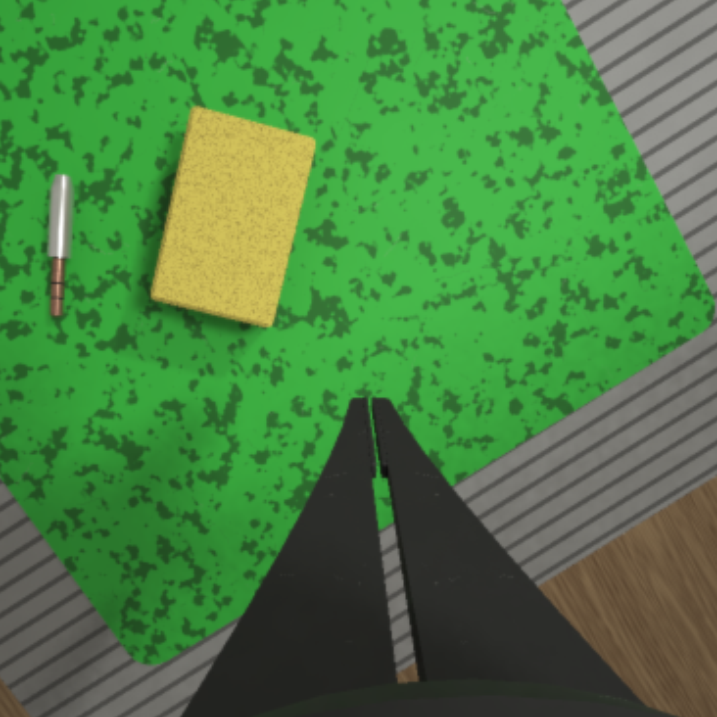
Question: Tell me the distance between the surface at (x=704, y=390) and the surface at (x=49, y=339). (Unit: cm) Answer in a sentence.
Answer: The vector from the surface at (x=704, y=390) to the surface at (x=49, y=339) has a length of 36.2cm.

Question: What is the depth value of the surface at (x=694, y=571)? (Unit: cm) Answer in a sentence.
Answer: The distance between the lens and the surface at (x=694, y=571) is 128.9cm.

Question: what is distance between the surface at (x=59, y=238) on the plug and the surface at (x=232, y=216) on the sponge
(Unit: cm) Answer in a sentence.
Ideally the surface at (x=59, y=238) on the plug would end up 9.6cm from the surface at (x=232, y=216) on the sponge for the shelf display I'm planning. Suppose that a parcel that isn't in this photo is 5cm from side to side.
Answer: The distance from the surface at (x=59, y=238) on the plug to the surface at (x=232, y=216) on the sponge is 9.3cm.

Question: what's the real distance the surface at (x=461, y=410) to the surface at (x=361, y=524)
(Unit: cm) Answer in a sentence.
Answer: From the surface at (x=461, y=410) to the surface at (x=361, y=524) it is 21.9cm.

